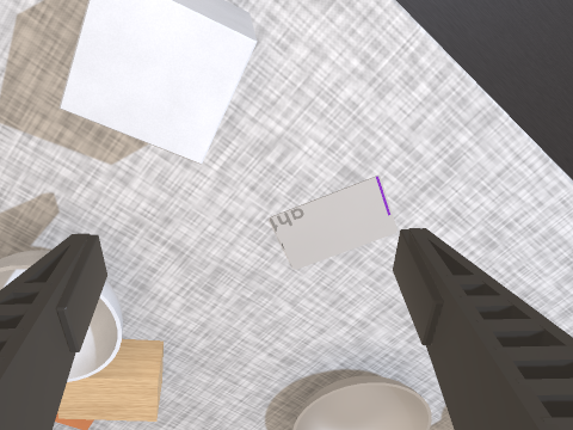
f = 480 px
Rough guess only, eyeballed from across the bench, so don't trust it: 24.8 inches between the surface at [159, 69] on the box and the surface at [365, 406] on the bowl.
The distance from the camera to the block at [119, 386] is 14.7 inches.
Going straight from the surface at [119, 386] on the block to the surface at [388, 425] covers 10.7 inches.
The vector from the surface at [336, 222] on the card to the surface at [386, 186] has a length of 1.8 inches.
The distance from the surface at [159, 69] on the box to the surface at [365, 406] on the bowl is 15.4 inches.
